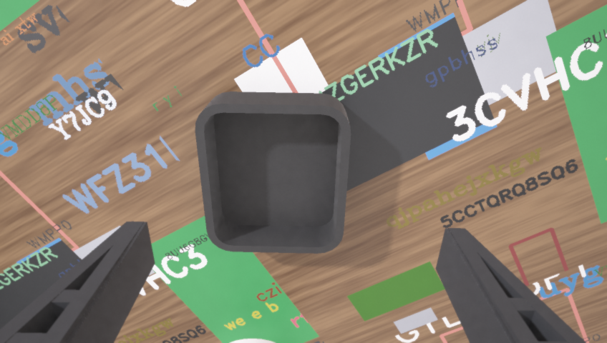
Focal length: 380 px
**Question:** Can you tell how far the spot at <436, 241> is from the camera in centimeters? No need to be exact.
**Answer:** 29 cm.

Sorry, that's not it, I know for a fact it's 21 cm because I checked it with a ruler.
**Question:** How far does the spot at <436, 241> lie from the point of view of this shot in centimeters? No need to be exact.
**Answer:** 21 cm.

